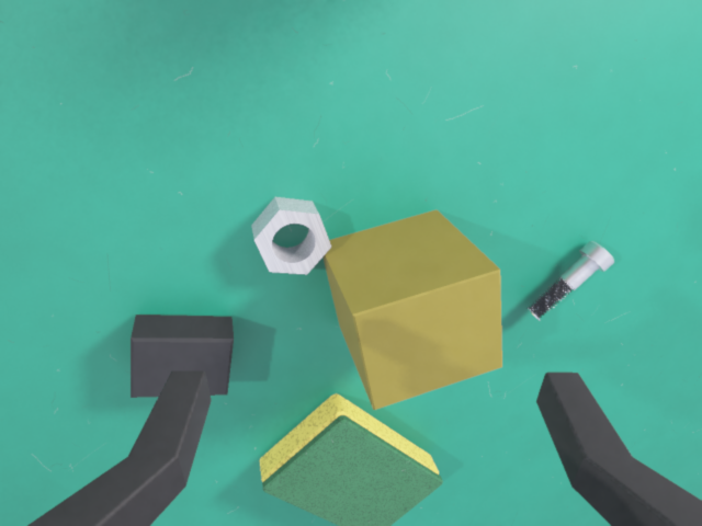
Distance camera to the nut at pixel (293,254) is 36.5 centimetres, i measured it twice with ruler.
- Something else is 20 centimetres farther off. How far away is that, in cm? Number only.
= 56.5
